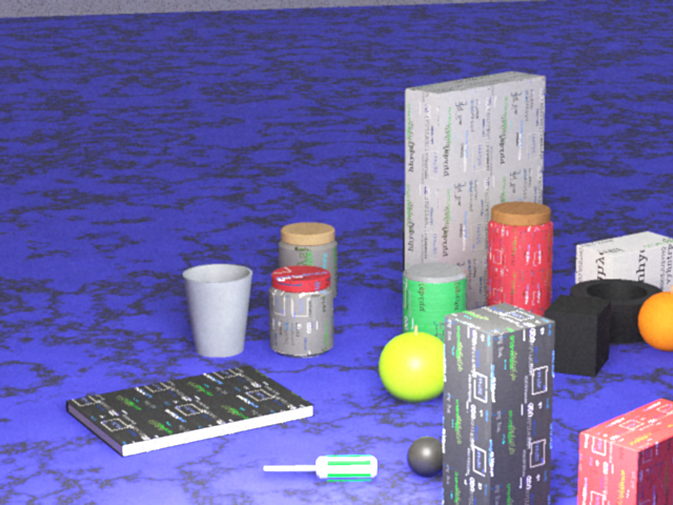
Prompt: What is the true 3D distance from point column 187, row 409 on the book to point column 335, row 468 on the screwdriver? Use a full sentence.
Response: In the real scene, point column 187, row 409 on the book and point column 335, row 468 on the screwdriver are separated by 0.2 m, point to point.

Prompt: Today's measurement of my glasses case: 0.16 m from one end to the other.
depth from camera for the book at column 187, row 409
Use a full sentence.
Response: Measured from the camera, the book at column 187, row 409 is 1.7 m away.

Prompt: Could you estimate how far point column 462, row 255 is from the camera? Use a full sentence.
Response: Along the camera's viewing axis, point column 462, row 255 is 2.1 m out.

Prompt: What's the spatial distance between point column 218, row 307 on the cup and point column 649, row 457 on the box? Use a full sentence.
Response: In the real scene, point column 218, row 307 on the cup and point column 649, row 457 on the box are separated by 0.6 m, point to point.

